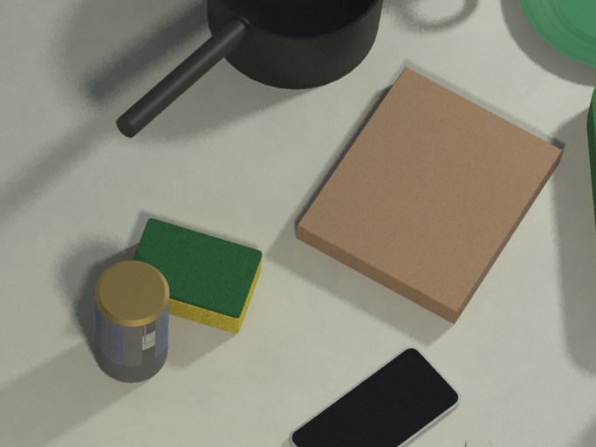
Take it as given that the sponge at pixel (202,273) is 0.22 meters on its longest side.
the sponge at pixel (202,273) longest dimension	0.22 meters
